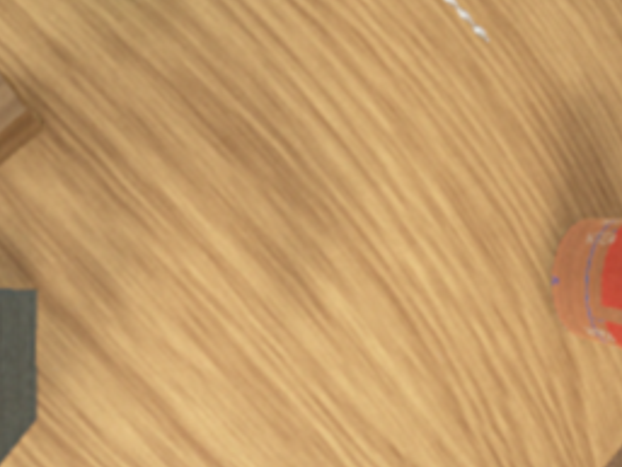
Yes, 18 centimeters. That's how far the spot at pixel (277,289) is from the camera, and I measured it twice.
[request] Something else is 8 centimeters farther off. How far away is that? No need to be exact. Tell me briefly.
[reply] That would be 26 centimeters.
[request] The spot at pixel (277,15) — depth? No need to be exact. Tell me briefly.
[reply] Seen from the camera, the spot at pixel (277,15) lies at a depth of 18 centimeters.
